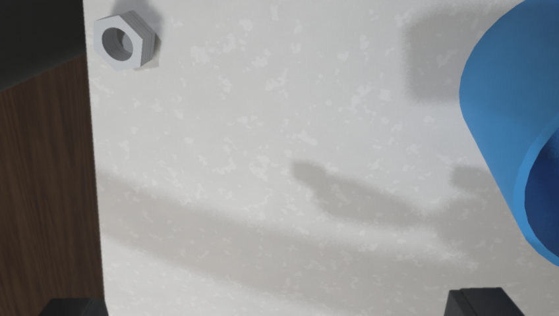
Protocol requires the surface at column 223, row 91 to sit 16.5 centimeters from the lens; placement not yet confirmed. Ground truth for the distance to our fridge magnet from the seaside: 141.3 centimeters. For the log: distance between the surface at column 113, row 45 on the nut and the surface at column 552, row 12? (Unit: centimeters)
19.5 centimeters
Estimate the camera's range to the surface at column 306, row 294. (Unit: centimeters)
27.9 centimeters
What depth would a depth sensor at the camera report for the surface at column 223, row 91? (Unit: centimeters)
20.3 centimeters
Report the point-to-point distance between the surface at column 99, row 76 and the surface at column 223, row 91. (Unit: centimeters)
7.4 centimeters
